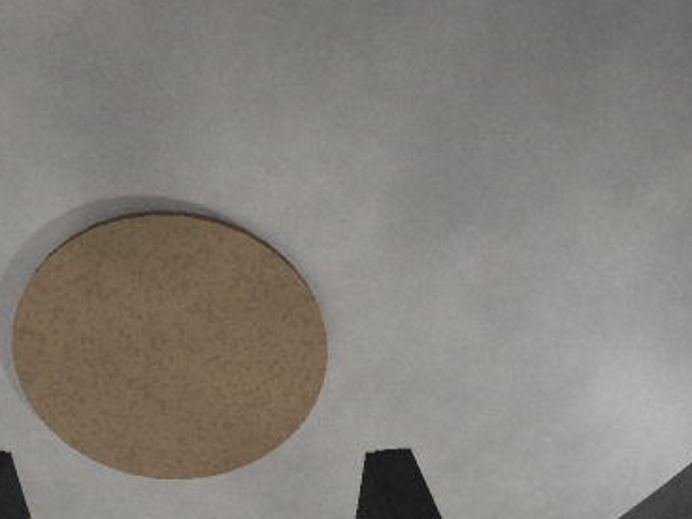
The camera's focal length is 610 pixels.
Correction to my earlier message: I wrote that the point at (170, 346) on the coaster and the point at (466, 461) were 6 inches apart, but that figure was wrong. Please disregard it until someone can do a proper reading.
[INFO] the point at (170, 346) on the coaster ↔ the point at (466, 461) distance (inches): 5
